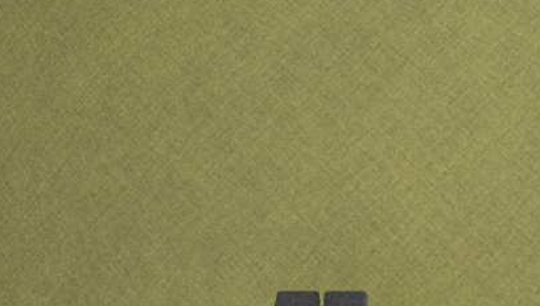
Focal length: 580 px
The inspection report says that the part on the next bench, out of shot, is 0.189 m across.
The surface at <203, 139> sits 0.232 m from the camera.
